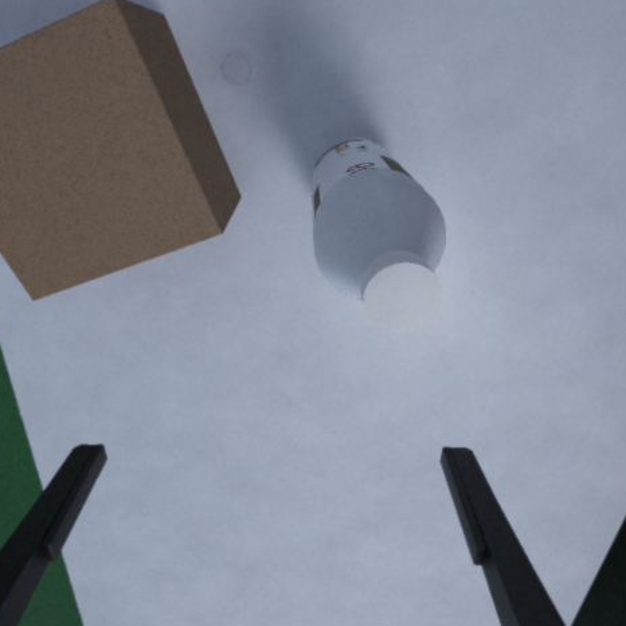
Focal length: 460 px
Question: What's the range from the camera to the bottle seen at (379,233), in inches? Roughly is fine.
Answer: Approx. 8 inches.

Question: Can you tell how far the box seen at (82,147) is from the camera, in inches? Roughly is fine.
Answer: Approx. 10 inches.

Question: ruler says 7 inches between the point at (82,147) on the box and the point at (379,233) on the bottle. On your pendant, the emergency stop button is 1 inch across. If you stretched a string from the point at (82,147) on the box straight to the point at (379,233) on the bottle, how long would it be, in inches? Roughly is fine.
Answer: 7 inches.

